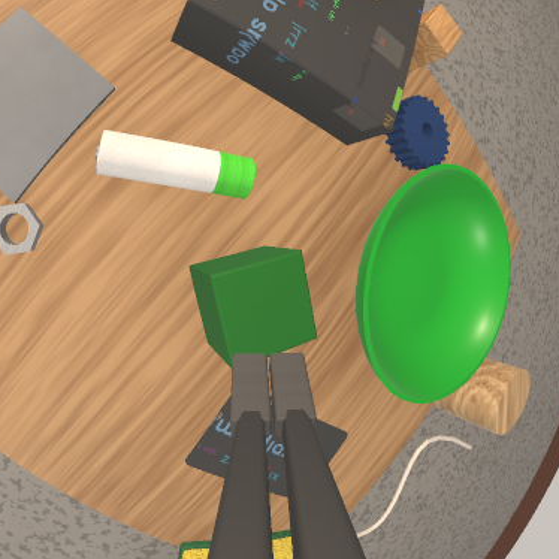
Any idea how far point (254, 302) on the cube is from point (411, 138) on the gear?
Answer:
Approx. 13.3 centimetres.
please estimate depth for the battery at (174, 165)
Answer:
Approx. 13.5 centimetres.
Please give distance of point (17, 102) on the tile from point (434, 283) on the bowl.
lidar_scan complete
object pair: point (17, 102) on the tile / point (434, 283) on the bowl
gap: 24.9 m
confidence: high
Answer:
Roughly 24.9 centimetres. The 24.9 m figure must have the wrong number or unit.
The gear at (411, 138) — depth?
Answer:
Approx. 19.1 centimetres.
